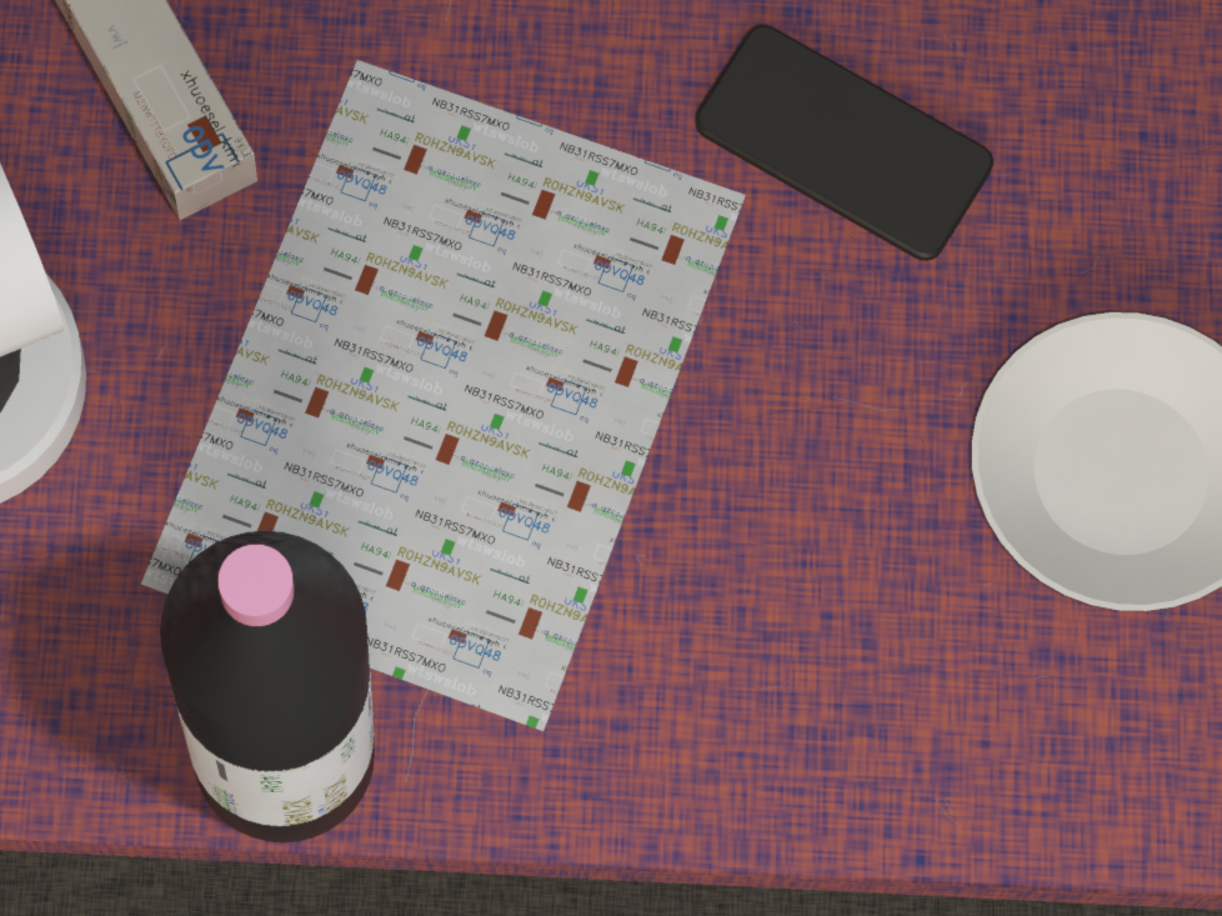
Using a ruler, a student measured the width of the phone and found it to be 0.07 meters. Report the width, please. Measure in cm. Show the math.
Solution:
True span = 7.0 cm (your figure)
There's nothing to calculate: the width is 7.0 cm.
